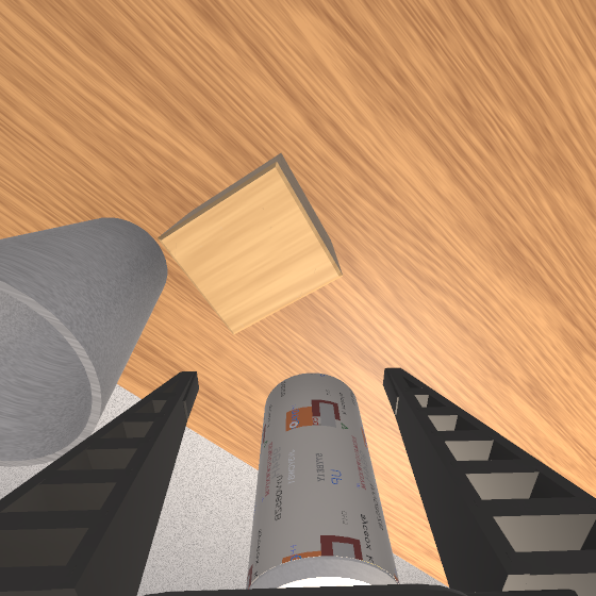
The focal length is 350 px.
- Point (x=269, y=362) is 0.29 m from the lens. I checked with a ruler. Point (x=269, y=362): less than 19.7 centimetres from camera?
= nope
